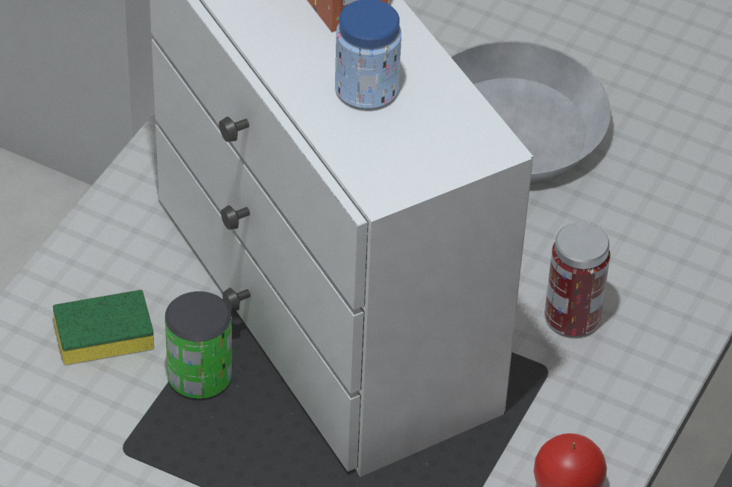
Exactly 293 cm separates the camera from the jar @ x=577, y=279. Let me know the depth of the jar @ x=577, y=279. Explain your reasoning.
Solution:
Depth ≈ 293.0 cm (your figure)
Answer: 293.0 cm
